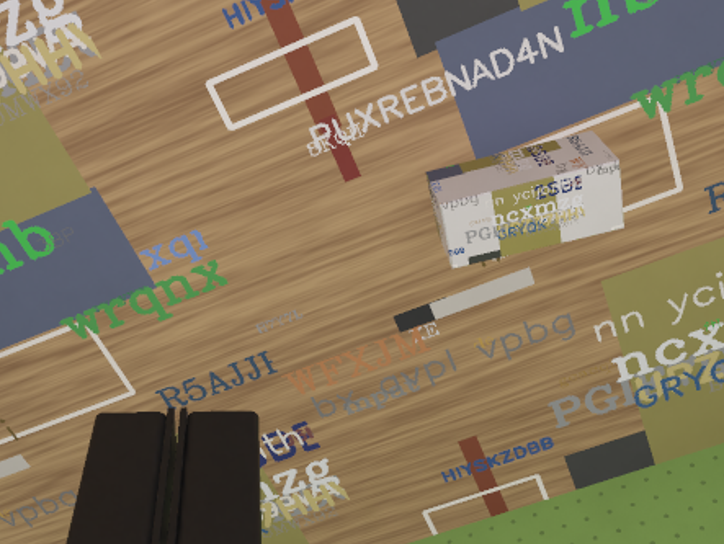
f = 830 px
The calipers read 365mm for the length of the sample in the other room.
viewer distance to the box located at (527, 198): 412mm
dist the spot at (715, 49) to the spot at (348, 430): 296mm
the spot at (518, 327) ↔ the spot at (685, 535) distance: 162mm
